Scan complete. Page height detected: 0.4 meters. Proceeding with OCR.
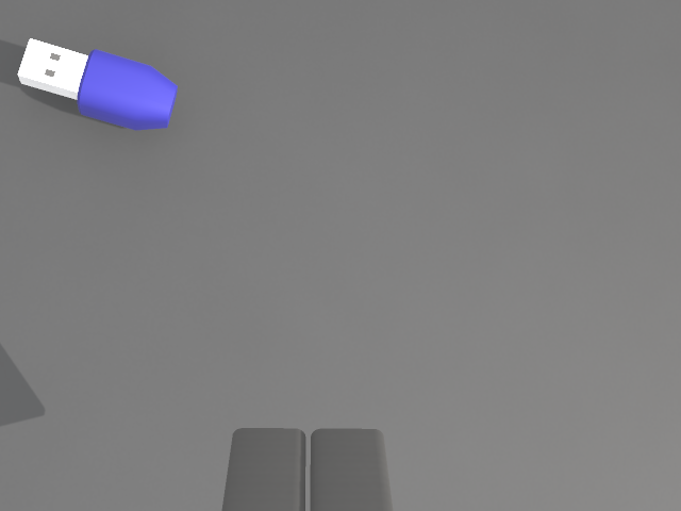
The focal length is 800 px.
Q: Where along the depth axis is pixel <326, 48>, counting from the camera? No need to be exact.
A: 0.18 meters
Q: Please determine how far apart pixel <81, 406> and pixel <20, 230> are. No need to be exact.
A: 0.04 meters
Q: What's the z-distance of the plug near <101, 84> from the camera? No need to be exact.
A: 0.15 meters
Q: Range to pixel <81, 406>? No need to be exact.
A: 0.16 meters
